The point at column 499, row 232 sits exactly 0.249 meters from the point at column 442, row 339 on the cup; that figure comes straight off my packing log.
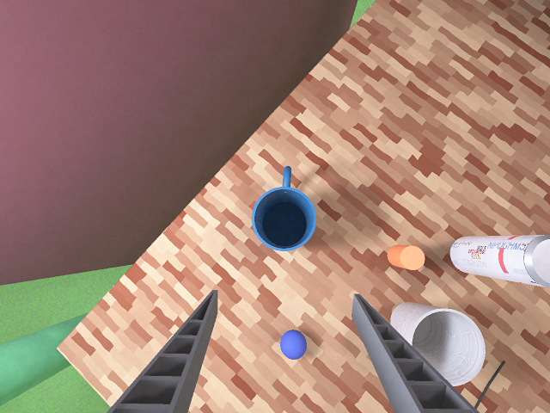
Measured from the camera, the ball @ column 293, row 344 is 0.496 meters away.
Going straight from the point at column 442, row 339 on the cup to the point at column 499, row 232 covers 0.249 meters.
